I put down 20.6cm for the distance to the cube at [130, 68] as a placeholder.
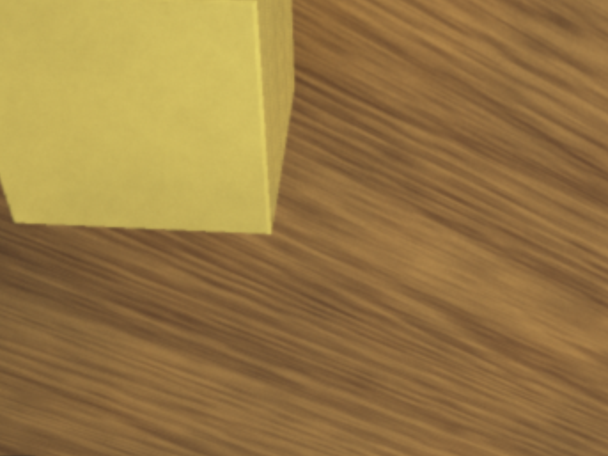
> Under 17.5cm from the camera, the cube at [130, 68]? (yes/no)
Yes.
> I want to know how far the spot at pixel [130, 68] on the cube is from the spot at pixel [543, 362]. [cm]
16.9cm.
